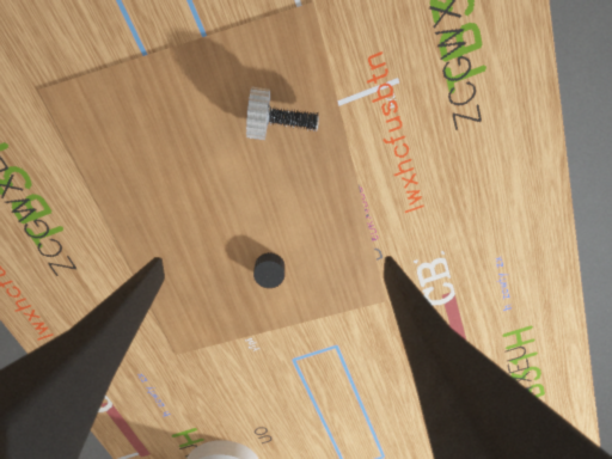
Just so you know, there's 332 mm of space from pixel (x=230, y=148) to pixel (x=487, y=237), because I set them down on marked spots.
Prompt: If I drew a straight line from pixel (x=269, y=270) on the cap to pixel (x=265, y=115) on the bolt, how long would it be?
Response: roughly 188 mm

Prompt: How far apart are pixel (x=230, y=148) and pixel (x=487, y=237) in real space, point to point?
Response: 332 mm

